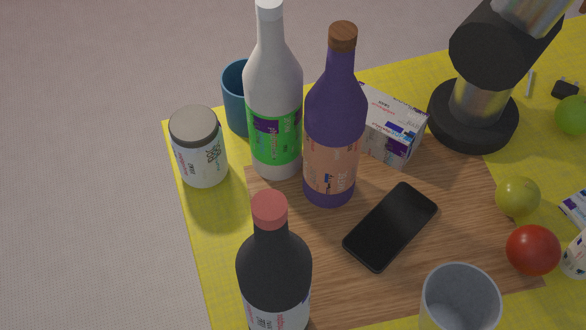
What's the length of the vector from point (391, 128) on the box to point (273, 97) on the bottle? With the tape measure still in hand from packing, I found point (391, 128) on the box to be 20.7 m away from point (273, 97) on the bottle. That 20.7 m doesn't fit this picture. I'd estimate 20.7 cm.
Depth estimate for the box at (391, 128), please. 77.6 cm.
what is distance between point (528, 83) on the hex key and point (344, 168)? 41 cm.
